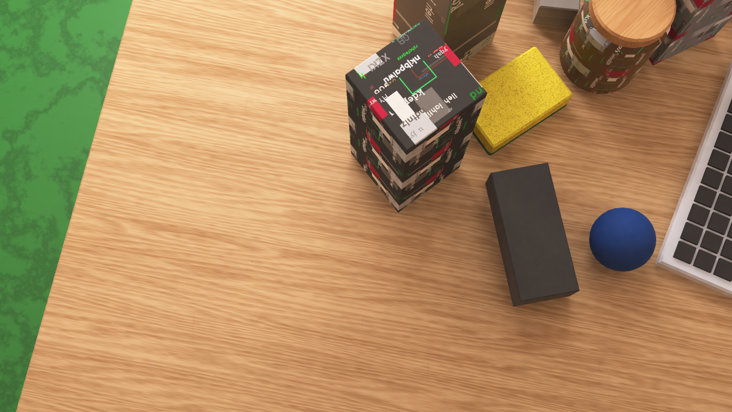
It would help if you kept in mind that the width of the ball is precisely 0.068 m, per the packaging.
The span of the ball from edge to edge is 0.068 m.
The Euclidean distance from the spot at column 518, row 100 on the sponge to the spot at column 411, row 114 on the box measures 0.258 m.
